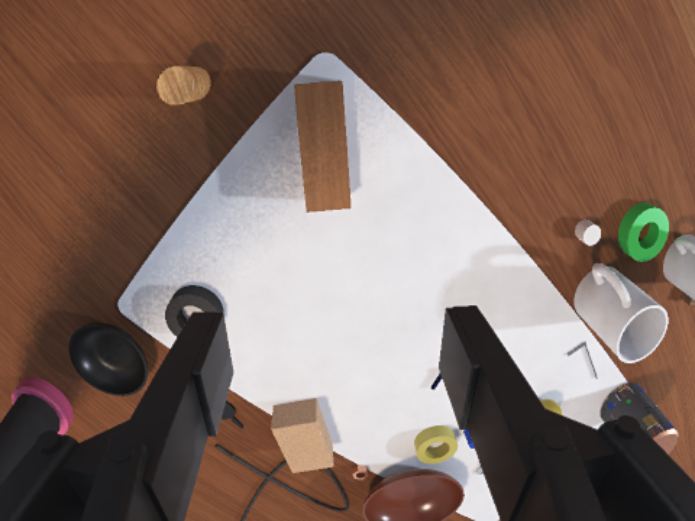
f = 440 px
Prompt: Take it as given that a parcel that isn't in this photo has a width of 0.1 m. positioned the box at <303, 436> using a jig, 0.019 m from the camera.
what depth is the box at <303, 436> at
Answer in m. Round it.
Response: 0.019 m can't be right. It looks like about 0.45 m.

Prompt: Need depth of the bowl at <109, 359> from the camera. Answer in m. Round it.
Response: 0.44 m

